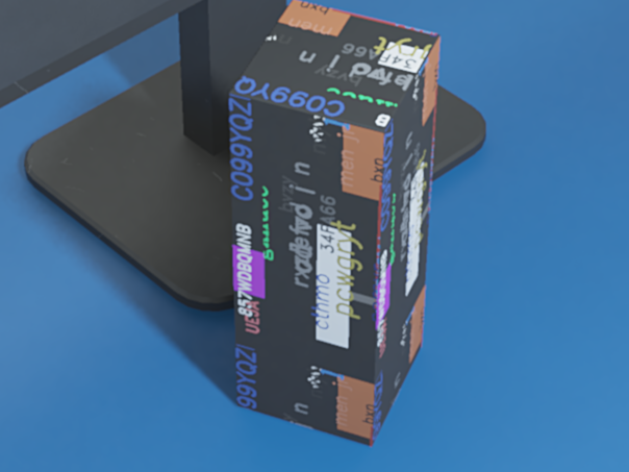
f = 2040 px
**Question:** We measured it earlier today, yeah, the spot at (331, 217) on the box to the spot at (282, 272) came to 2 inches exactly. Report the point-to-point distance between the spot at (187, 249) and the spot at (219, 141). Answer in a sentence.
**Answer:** In the real scene, the spot at (187, 249) and the spot at (219, 141) are separated by 3.3 inches, point to point.

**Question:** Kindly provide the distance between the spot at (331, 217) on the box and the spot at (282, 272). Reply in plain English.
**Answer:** Straight-line distance, the spot at (331, 217) on the box to the spot at (282, 272): 2 inches.

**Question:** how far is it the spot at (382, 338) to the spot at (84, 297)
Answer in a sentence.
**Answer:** The Euclidean distance from the spot at (382, 338) to the spot at (84, 297) measures 7.9 inches.

